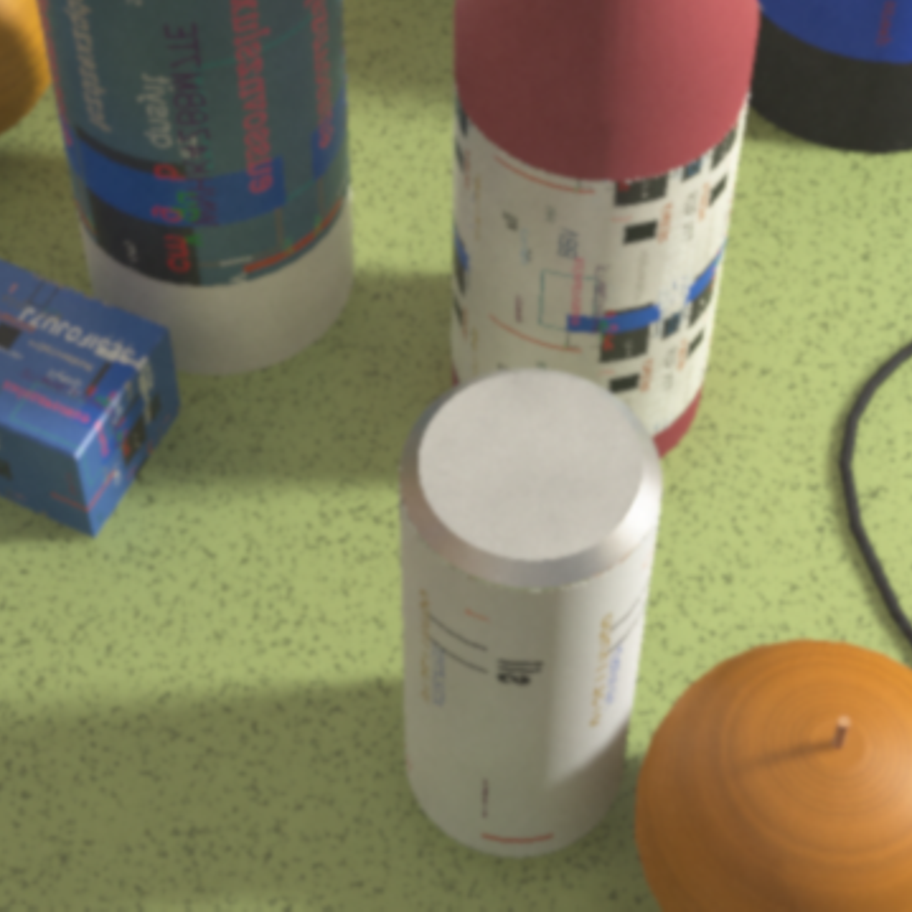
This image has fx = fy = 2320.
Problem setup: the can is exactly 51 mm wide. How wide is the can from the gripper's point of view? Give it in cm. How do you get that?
True size = 5.1 cm (from the question)
So the width is 5.1 cm.
